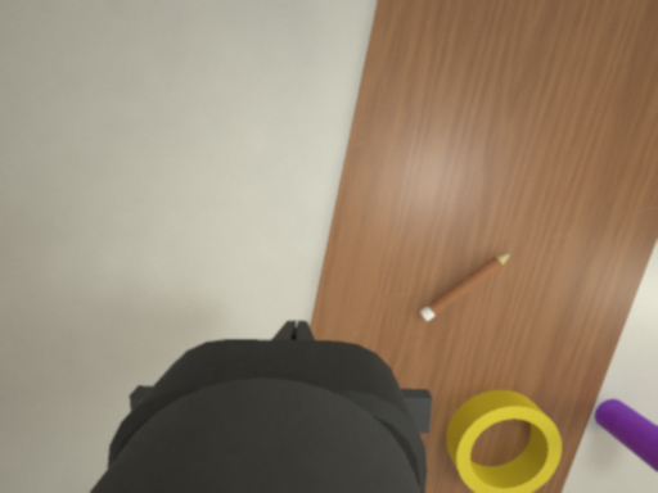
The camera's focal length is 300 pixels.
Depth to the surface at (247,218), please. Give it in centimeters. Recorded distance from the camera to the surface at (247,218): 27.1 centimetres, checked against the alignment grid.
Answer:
Depth: 27.1 centimetres.
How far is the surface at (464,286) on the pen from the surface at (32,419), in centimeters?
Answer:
It comes to 43.4 centimetres.
